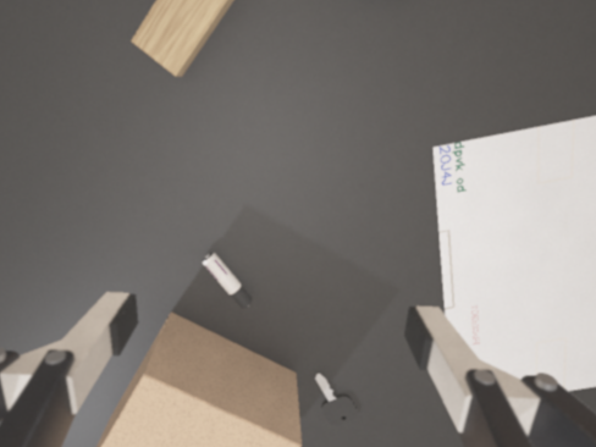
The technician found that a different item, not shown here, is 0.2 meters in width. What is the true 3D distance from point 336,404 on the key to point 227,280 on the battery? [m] 0.137 meters.
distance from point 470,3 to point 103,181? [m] 0.245 meters.
